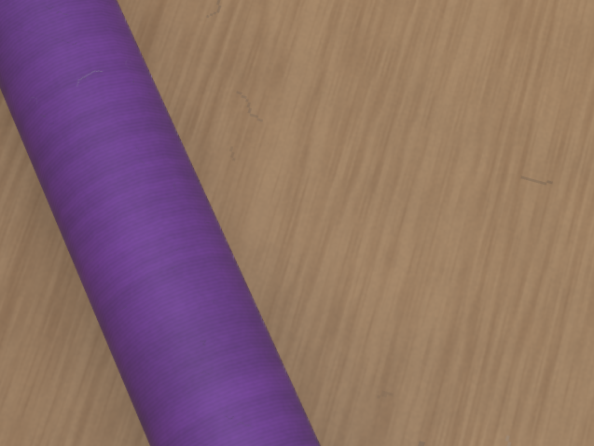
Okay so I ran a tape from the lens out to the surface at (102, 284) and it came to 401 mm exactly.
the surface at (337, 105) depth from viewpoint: 449 mm
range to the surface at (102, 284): 401 mm
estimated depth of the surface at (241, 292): 402 mm
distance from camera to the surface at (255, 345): 394 mm
